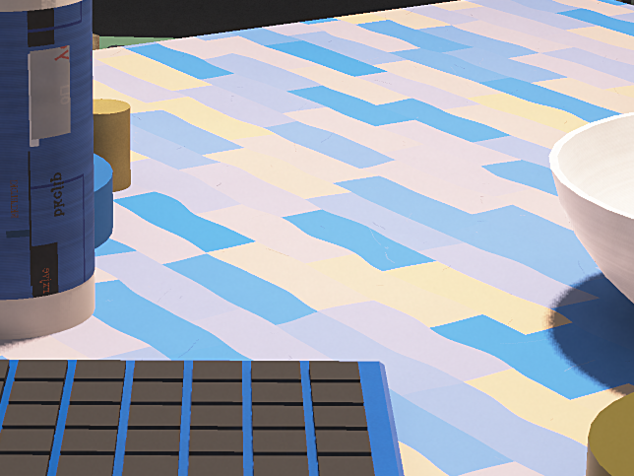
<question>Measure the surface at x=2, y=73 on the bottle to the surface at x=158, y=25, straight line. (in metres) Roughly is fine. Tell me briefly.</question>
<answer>Around 3.29 m, point to point.</answer>
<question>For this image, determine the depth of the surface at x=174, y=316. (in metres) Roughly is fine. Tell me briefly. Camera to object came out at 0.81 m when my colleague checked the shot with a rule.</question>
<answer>The depth is 0.81 m.</answer>
